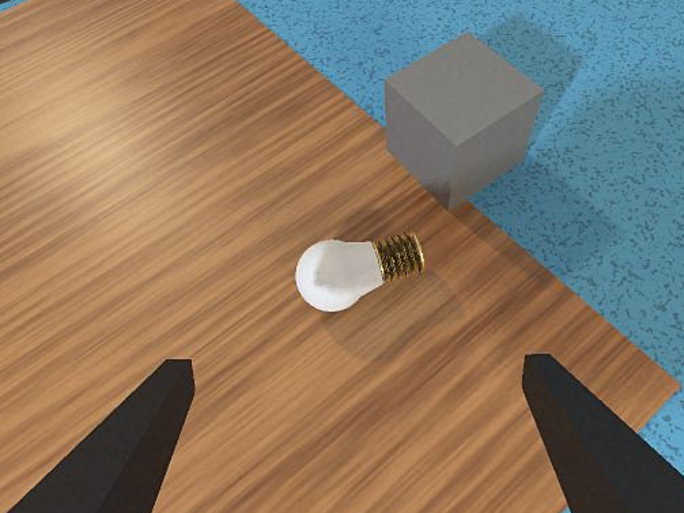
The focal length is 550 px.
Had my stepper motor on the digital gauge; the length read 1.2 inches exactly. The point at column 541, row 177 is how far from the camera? The depth of the point at column 541, row 177 is 7.7 inches.
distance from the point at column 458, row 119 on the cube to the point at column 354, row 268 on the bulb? Straight-line distance, the point at column 458, row 119 on the cube to the point at column 354, row 268 on the bulb: 2.2 inches.
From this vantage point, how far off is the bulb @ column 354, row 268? Relative to the camera, the bulb @ column 354, row 268 sits at a depth of 6.4 inches.
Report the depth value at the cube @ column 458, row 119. Along the camera's viewing axis, the cube @ column 458, row 119 is 6.5 inches out.
